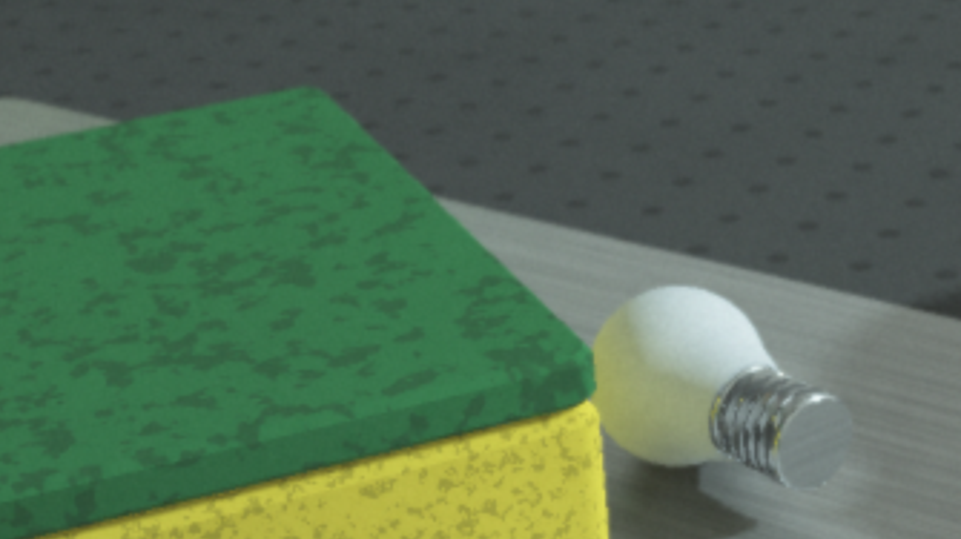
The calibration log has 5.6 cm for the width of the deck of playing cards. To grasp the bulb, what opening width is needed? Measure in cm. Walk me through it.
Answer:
Distance from the camera ≈ 30.5 cm
Edges: (662, 463), (761, 351)
Span in pixels = √((761 − 662)² + (463 − 351)²) = 149 px
Focal length ≈ 2600 px
Physical span = distance from the camera × span in pixels / focal length = 30.5 × 149 / 2600 = 1.7 cm
